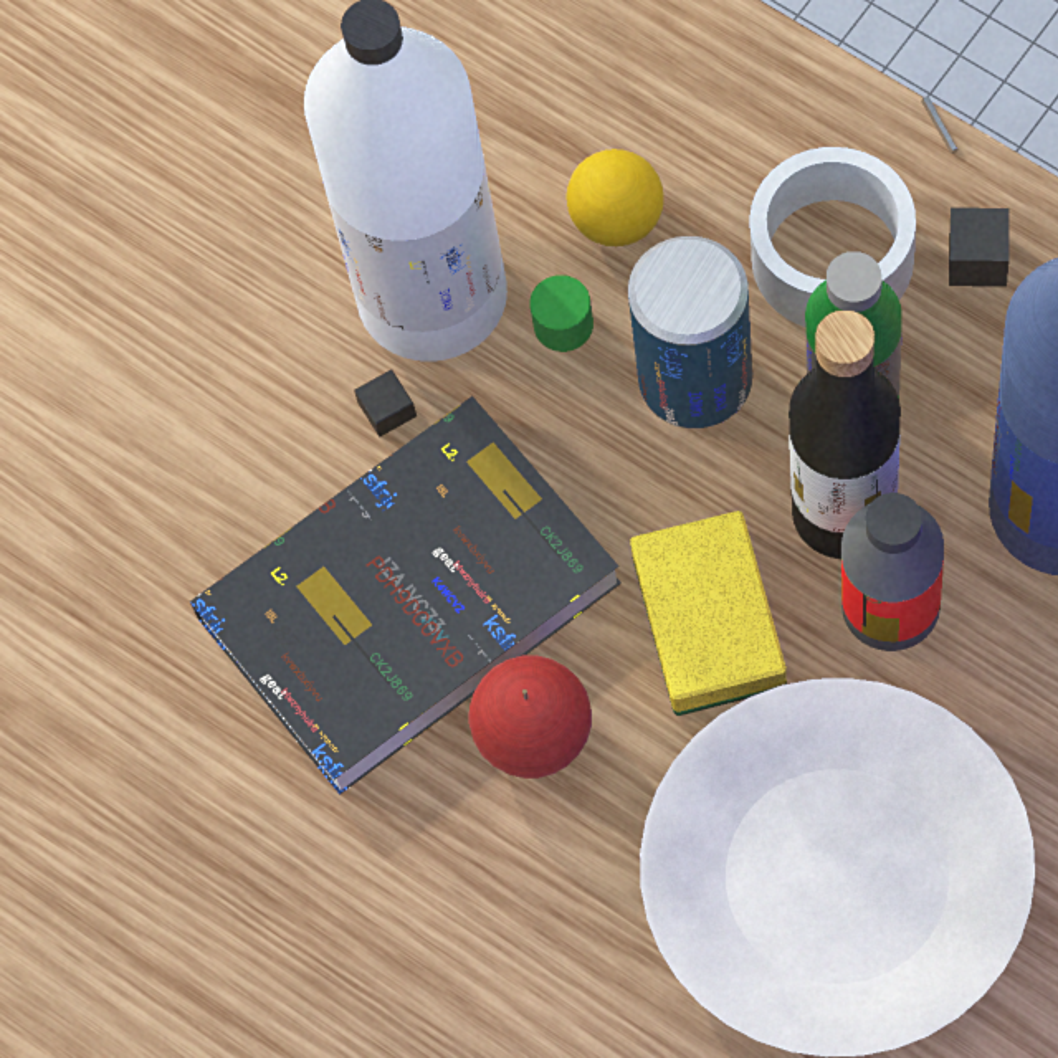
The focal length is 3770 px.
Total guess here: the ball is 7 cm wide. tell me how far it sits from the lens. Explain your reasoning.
True span ≈ 5.5 cm
Endpoints: (567, 197), (663, 197)
Span in pixels = 663 − 567 = 96 px
Distance from the camera = focal length × true span / span in pixels = 3770 × 5.5 / 96 = 216.0 cm
